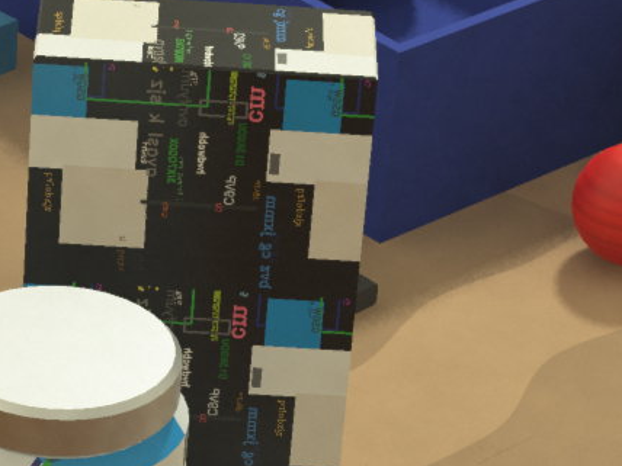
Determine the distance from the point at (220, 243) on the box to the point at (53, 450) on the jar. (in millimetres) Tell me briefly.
Estimated: 122 mm.

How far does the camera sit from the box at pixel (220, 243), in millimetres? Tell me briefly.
About 1042 mm from the camera.

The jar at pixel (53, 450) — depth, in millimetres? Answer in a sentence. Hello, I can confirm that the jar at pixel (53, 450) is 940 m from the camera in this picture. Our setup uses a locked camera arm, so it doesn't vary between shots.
940 m can't be right. It looks like about 939 mm.

